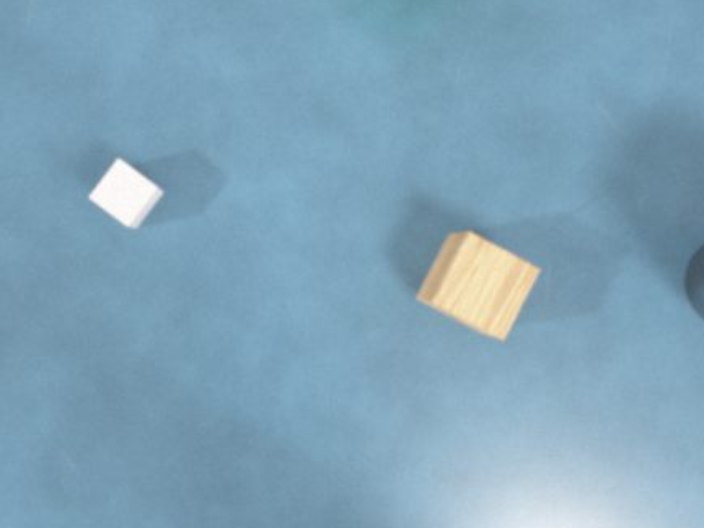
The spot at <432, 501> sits 43.2 cm from the camera.
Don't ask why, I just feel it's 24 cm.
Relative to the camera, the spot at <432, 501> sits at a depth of 43.2 cm.
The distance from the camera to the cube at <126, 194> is 38.1 cm.
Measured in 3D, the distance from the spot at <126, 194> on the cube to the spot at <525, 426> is 26.4 cm.
